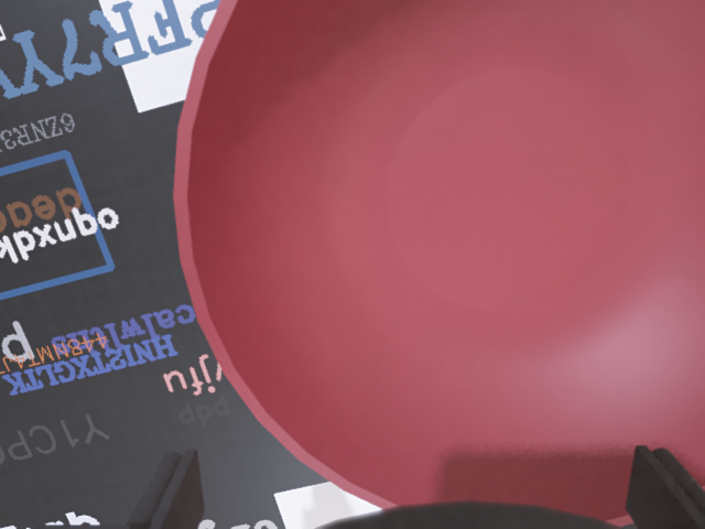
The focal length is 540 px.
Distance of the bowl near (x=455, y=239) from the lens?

It's about 6.3 in away.

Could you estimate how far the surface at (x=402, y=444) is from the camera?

It's roughly 6 in from the lens.

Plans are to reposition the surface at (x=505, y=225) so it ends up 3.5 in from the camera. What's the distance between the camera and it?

Depth: 6.3 in.

